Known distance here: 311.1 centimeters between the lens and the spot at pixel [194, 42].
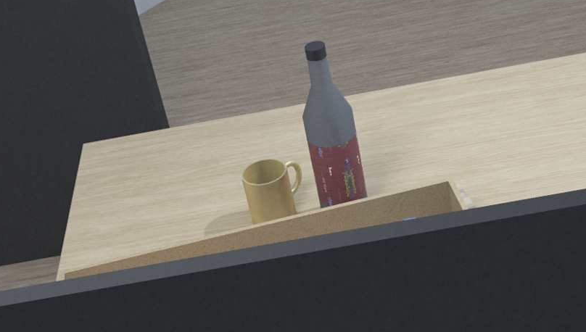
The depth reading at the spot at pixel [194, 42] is 311.1 centimeters.
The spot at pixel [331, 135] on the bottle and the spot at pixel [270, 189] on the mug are 11.6 centimeters apart.
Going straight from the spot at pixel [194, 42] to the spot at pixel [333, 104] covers 186.1 centimeters.
